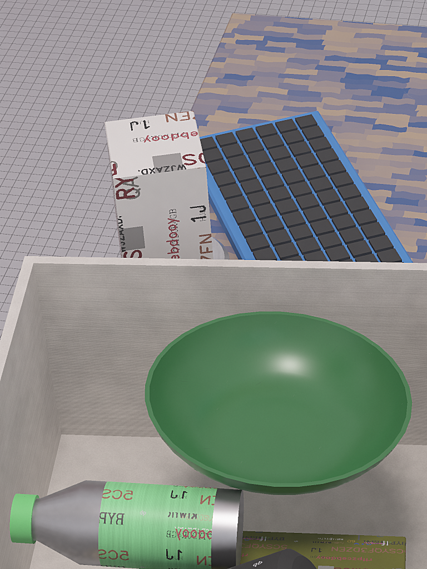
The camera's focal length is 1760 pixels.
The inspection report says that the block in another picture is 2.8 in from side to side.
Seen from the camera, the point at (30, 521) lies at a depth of 42.2 in.
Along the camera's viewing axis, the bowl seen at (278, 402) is 45.9 in out.
